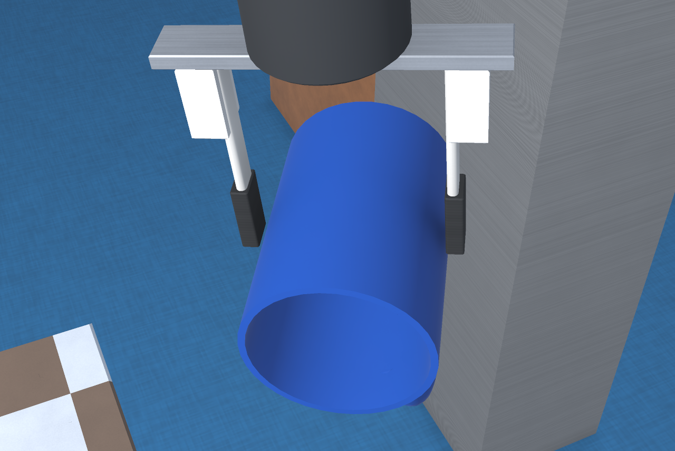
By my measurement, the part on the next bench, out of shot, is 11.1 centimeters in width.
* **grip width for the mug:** 7.5 centimeters
